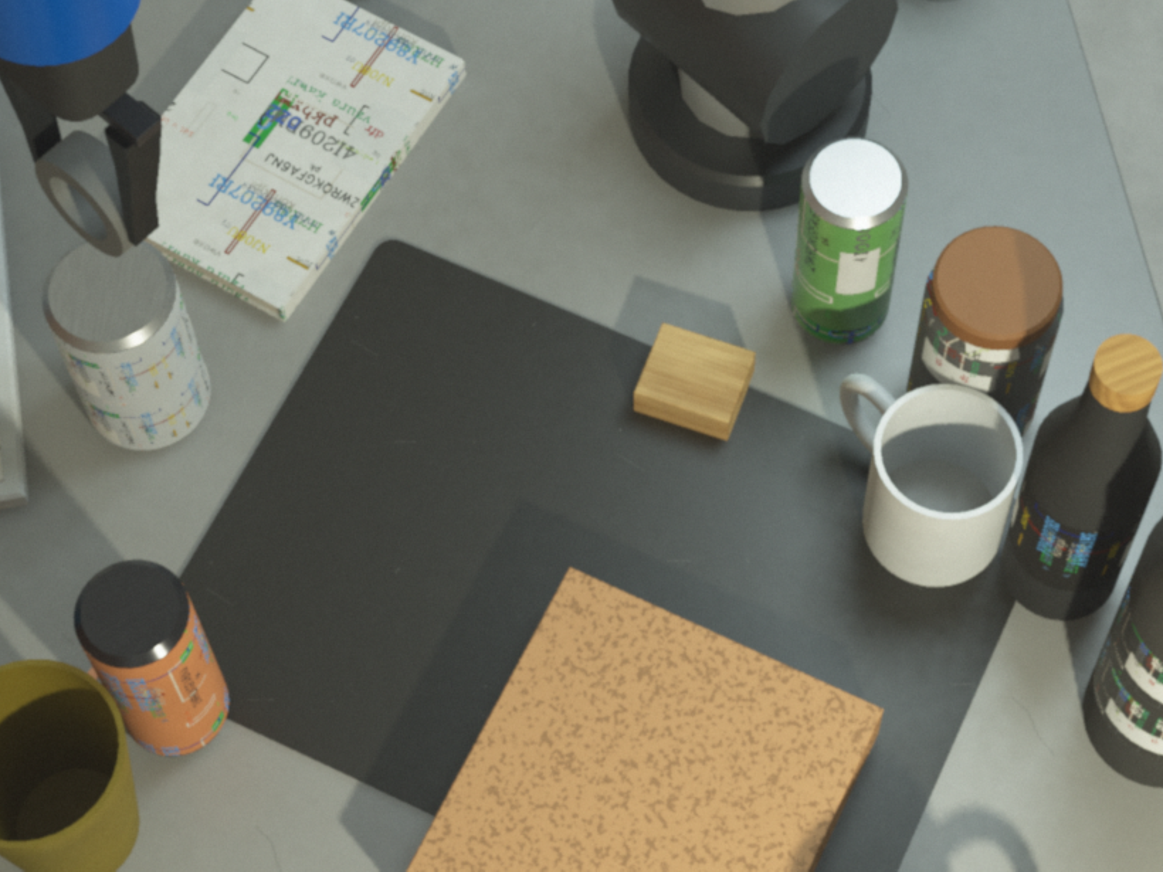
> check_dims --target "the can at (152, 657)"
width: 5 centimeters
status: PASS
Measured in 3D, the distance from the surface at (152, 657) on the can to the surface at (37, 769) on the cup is 14 centimeters.
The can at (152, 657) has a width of 5 centimeters.
